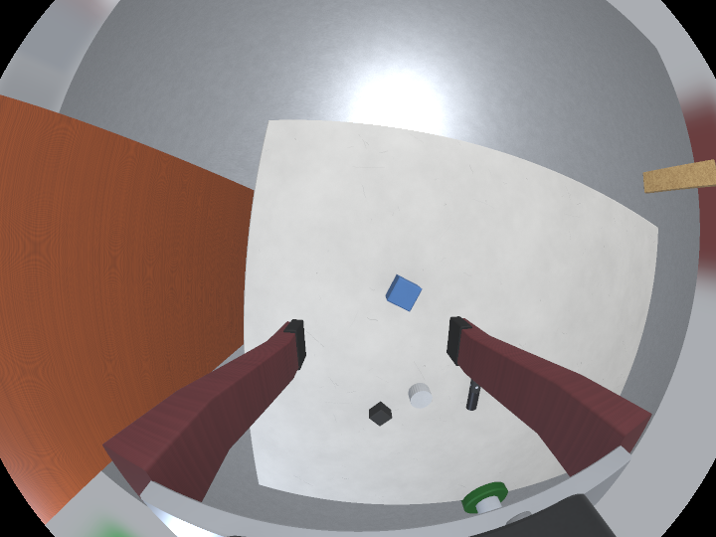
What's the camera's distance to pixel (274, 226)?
Approx. 25.9cm
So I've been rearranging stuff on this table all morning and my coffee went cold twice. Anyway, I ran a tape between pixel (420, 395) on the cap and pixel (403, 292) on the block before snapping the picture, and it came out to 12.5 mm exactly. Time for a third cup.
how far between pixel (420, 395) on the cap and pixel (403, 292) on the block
Roughly 12.5cm. The 12.5 mm figure must have the wrong number or unit.
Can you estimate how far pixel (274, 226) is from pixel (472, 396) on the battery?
Approx. 30.6cm
